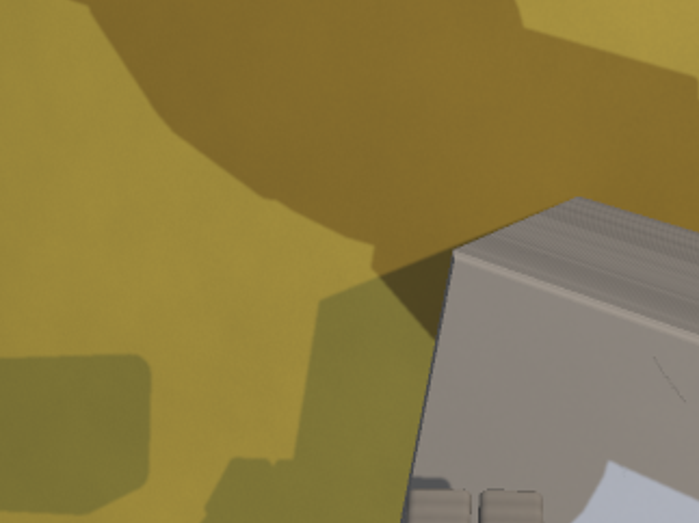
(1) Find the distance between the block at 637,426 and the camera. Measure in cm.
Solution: 13.4
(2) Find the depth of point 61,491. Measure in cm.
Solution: 28.1
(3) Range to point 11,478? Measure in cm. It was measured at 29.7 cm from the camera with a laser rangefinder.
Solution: 29.7
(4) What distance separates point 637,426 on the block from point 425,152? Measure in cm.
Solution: 8.5
